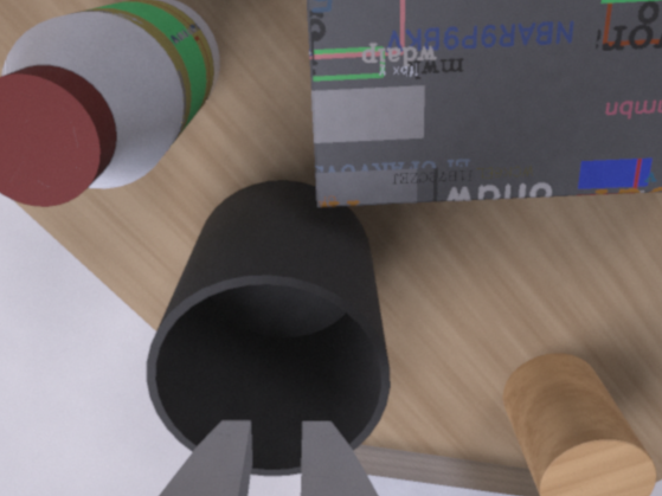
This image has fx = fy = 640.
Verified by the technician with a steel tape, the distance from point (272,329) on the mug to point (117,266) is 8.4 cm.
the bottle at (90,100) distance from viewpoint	15.4 cm
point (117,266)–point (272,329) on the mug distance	8.4 cm
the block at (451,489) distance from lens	34.9 cm
